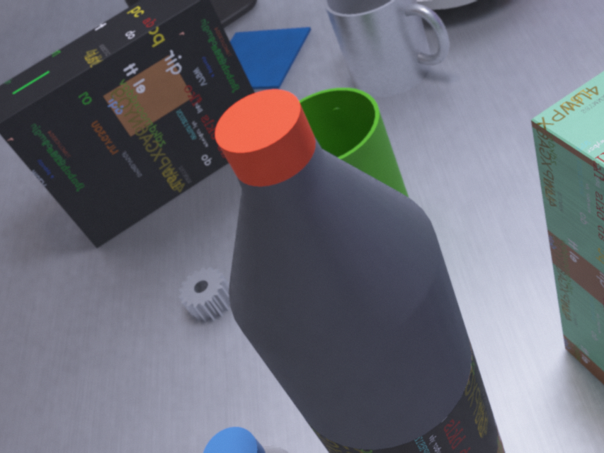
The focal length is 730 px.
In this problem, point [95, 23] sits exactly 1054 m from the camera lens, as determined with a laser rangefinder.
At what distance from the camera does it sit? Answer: I think there's been a mix-up: it looks like 1054 millimeters, not 1054 m.
